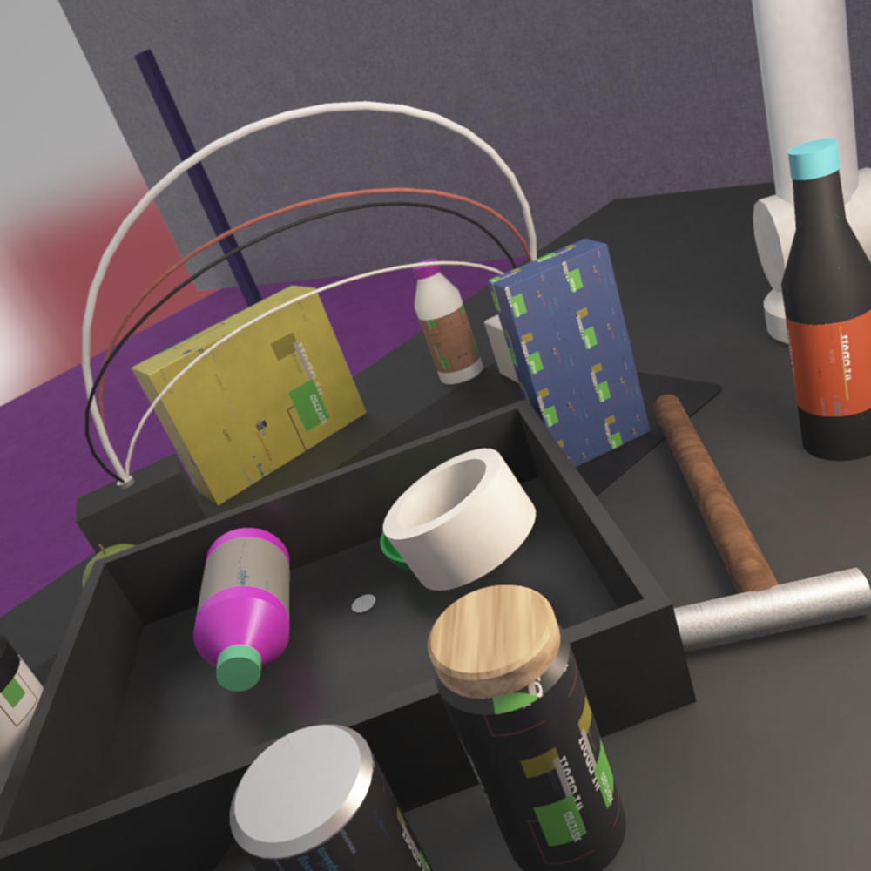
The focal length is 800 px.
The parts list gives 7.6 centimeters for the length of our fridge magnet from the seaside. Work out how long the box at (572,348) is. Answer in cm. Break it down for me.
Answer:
Distance from the camera ~ 69.3 cm
Opposite edges: (545, 256), (605, 452)
Size in the image = sqrt((605 - 545)**2 + (452 - 256)**2) = 205 px
Real size = distance from the camera * size in the image / focal length = 69.3 * 205 / 800 = 17.8 cm
